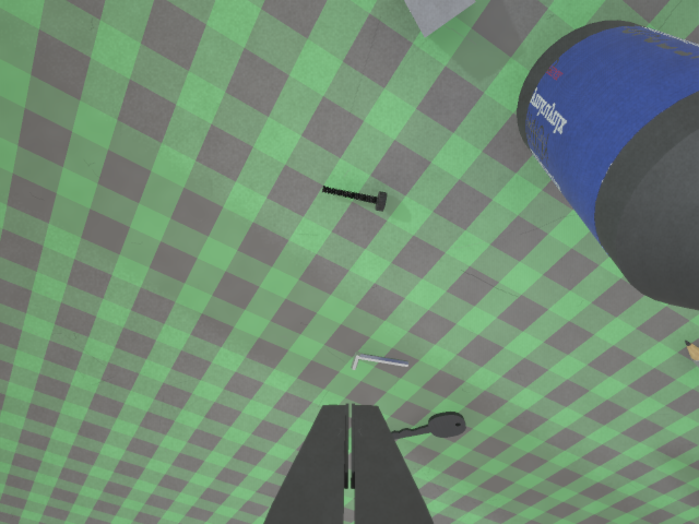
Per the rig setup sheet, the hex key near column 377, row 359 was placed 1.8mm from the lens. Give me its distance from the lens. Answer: It looks closer to 296mm, so I'd double-check that 1.8mm.
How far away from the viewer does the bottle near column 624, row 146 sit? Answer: Close to 125mm.
